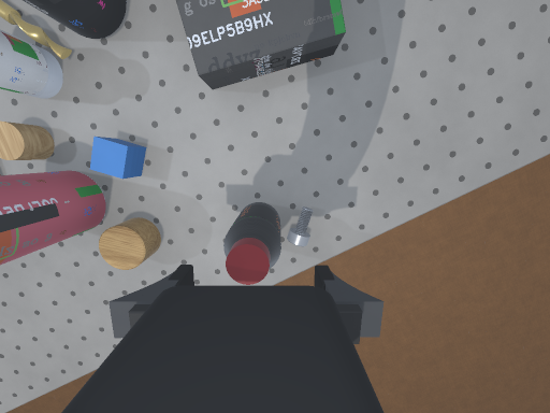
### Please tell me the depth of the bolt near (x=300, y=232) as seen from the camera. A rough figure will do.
It's roughly 24cm from the lens.

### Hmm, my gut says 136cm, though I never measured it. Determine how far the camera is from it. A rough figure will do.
24cm or so.

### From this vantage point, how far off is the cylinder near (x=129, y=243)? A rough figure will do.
Estimated at 23cm.

